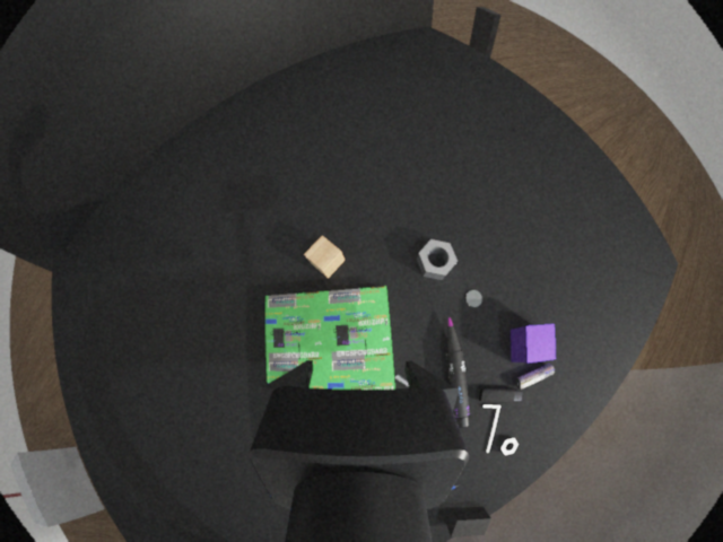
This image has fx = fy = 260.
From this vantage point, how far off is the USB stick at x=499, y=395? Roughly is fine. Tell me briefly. Roughly 0.24 meters from the viewpoint.
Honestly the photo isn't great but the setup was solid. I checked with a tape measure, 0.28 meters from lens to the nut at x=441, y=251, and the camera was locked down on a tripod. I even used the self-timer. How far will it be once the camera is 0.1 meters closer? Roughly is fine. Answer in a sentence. Going by the figure you gave, it's 0.18 meters.
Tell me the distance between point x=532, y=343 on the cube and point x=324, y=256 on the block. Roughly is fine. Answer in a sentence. It comes to 0.23 meters.
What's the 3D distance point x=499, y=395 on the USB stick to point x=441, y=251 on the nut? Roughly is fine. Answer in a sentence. It comes to 0.17 meters.
